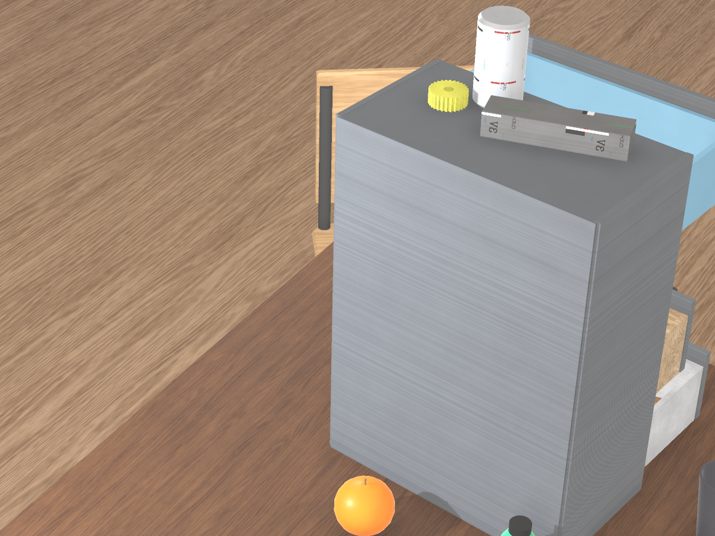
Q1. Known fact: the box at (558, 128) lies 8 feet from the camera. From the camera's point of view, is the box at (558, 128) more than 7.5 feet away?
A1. yep

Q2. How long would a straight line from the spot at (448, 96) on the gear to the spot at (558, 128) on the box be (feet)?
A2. I get 0.7 feet.

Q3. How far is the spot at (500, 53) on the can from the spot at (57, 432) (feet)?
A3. 8.2 feet

